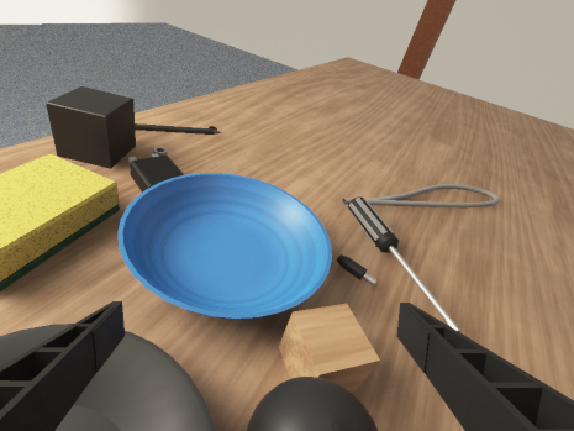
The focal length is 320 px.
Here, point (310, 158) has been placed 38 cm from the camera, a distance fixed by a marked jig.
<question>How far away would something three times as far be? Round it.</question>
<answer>114 cm</answer>
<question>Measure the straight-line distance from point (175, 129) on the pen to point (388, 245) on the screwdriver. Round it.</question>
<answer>25 cm</answer>
